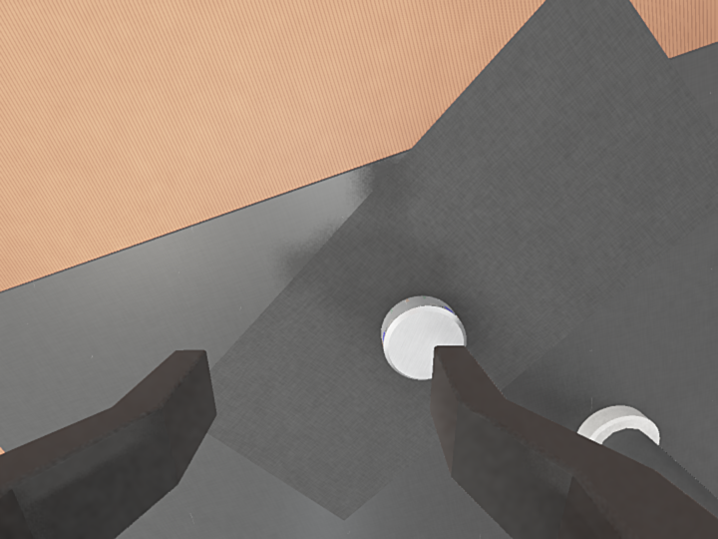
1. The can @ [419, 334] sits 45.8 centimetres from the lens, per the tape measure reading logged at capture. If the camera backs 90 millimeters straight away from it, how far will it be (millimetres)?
548 millimeters
